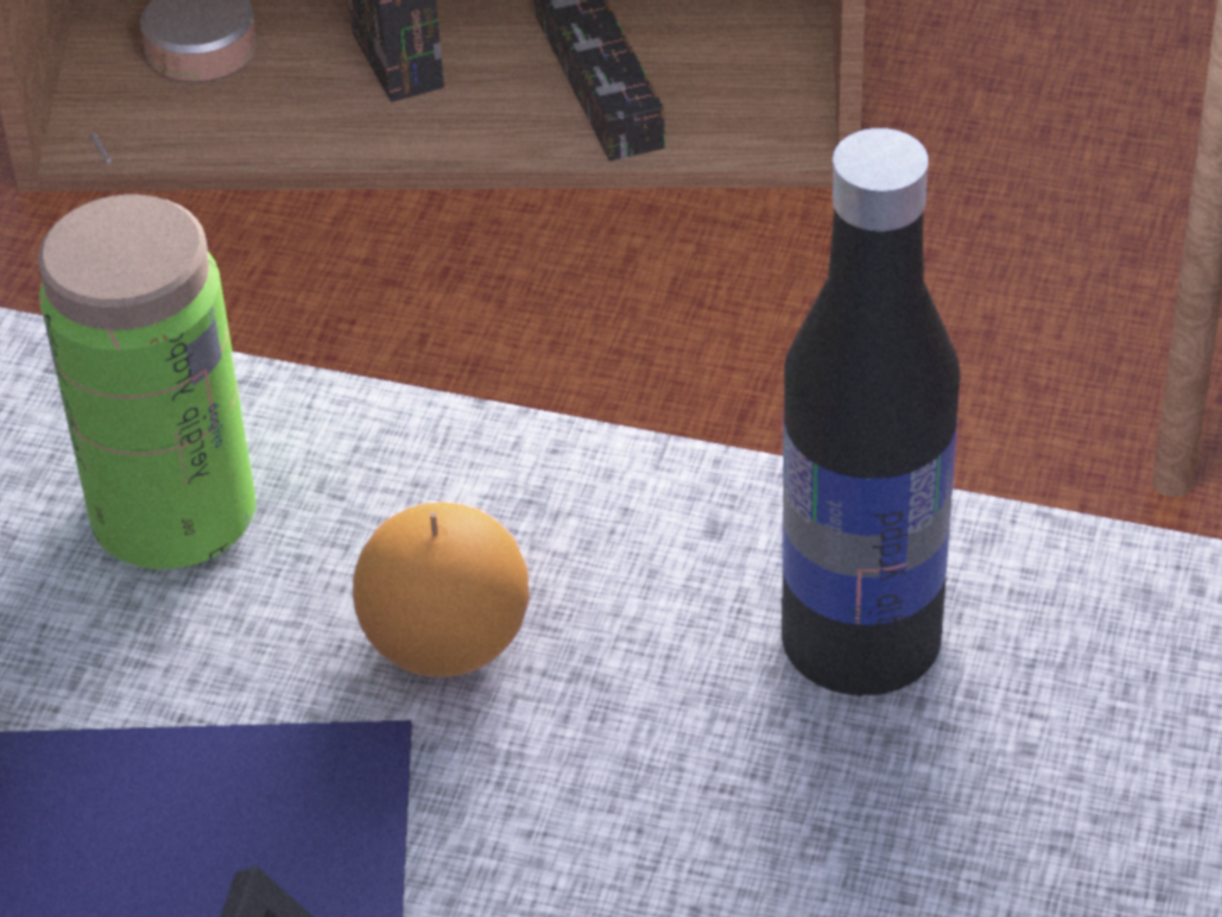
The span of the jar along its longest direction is 0.146m.
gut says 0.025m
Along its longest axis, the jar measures 0.146m.
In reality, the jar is 0.062m wide.
